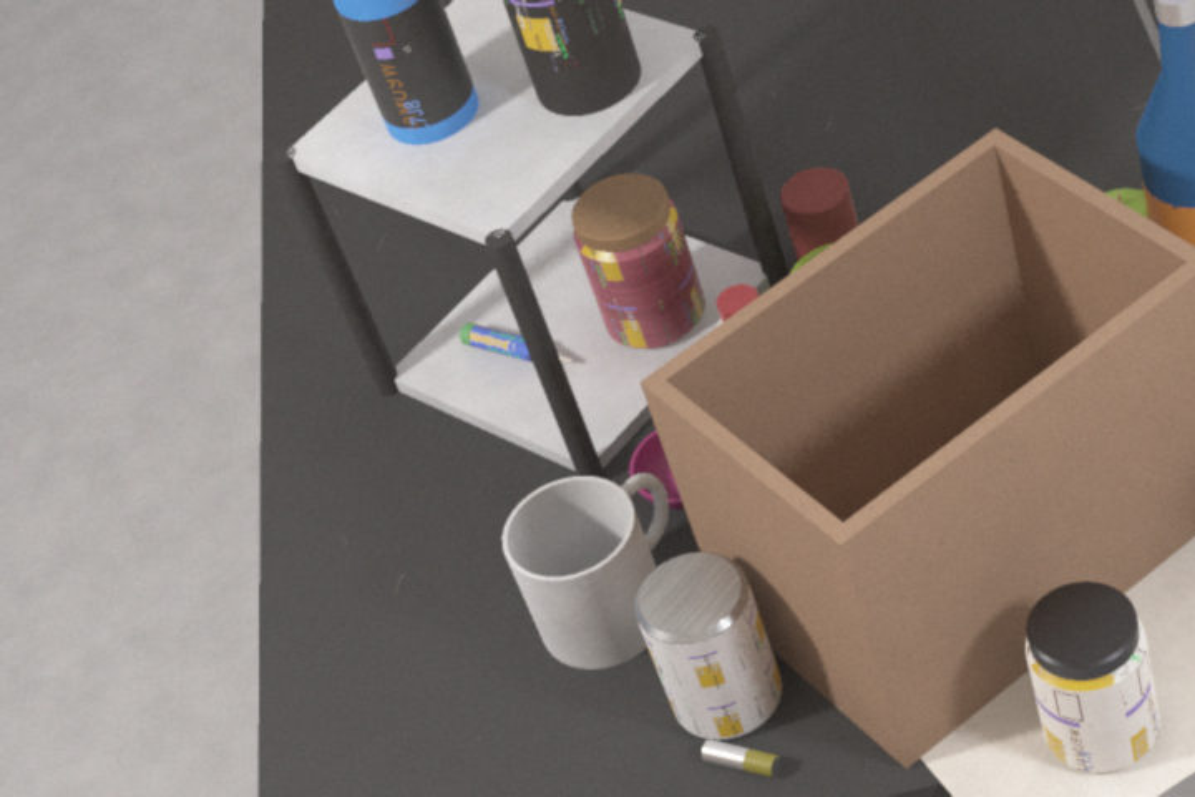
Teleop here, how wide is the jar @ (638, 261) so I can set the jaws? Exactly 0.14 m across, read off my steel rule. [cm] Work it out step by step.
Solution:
Actual span ≈ 14.0 cm (your figure)
No estimate is needed, so the answer is 14.0 cm.
